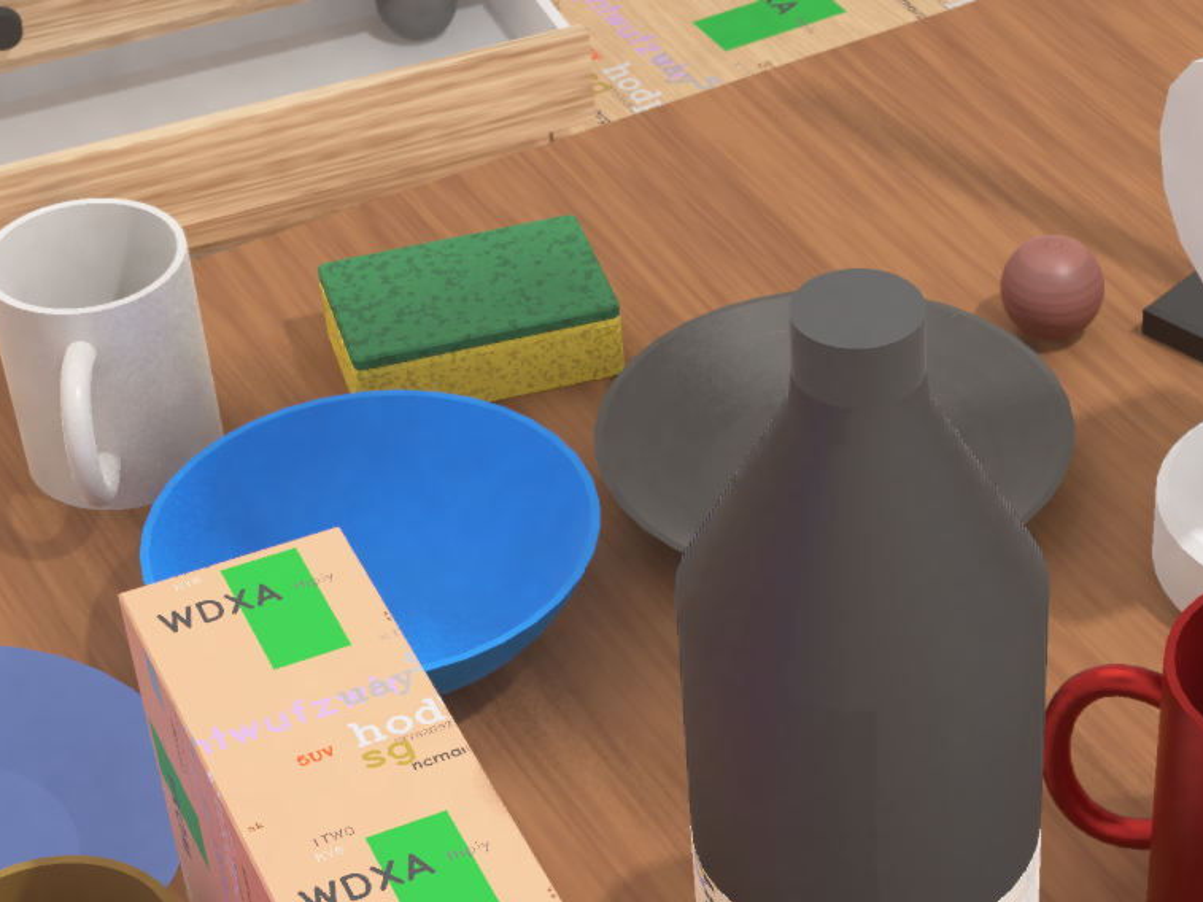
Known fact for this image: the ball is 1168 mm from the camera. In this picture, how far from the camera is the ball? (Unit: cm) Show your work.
Depth ≈ 116.8 cm (from the question)
Answer: 116.8 cm
